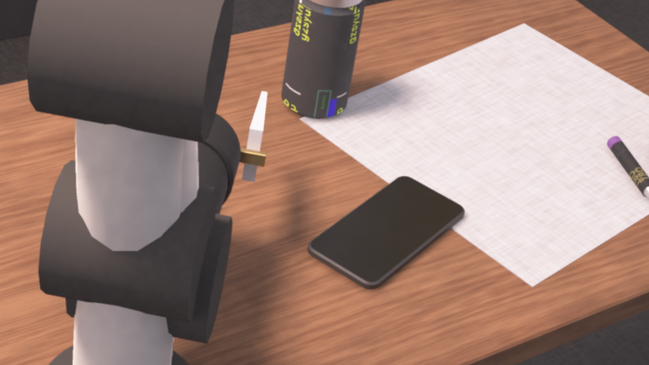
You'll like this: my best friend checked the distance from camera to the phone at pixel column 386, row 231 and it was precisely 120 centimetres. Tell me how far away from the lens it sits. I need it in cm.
120 centimetres
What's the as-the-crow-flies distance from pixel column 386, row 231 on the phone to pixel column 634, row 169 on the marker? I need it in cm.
approx. 29.6 centimetres
